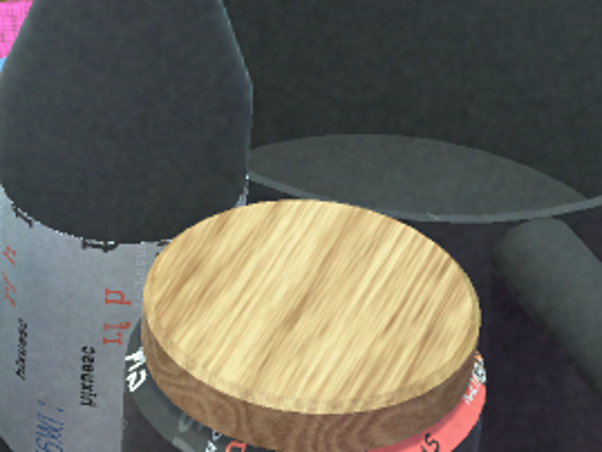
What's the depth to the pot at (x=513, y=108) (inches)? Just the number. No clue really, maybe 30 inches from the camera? 36.5
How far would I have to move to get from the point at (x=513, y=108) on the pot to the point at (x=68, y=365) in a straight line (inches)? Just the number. 9.4
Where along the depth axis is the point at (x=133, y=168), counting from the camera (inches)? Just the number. 27.4
